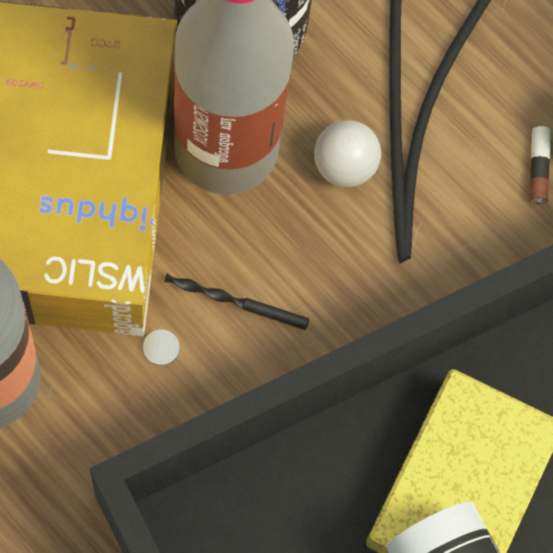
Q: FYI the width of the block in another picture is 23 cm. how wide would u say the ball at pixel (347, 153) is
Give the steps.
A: Depth ≈ 103.2 cm
Edge pixels: (319, 172), (375, 135)
Span in pixels = √((375 − 319)² + (172 − 135)²) = 67 px
Focal length ≈ 1850 px
Physical span = depth × span in pixels ÷ focal length = 103.2 × 67 ÷ 1850 = 3.7 cm
